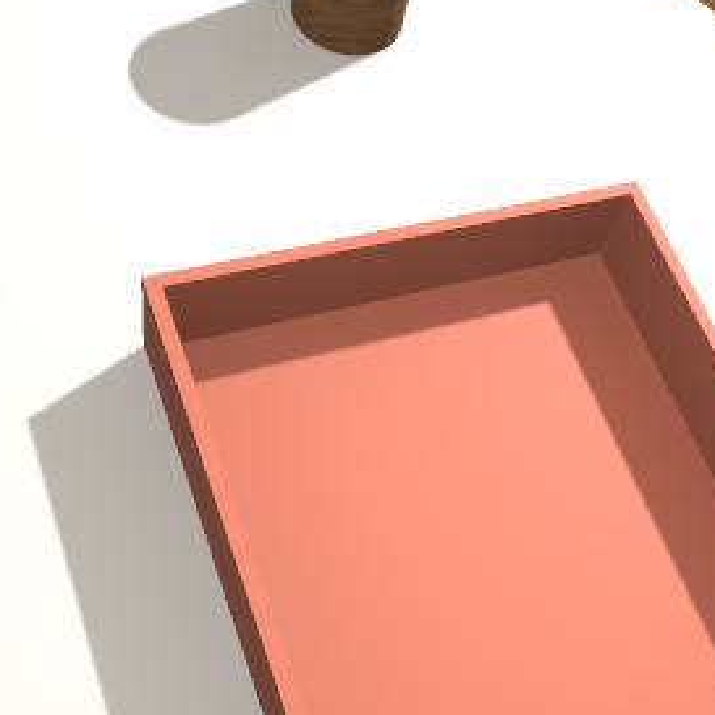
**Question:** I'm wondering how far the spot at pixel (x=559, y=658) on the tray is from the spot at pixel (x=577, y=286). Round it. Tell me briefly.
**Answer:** Straight line: 11 cm.

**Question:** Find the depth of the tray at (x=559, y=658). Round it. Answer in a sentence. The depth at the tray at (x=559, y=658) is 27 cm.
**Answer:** It's 27 cm, as stated.

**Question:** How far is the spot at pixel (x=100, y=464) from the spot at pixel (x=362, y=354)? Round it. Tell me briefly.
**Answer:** 7 cm

